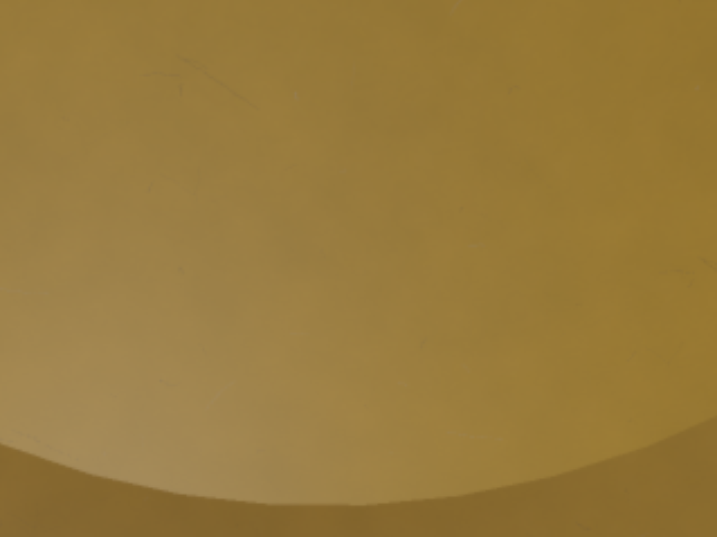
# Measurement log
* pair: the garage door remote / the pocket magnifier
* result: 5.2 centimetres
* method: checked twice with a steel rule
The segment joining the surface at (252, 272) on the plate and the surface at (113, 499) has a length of 4.4 centimetres.
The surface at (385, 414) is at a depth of 13.8 centimetres.
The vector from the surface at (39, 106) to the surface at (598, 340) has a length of 6.6 centimetres.
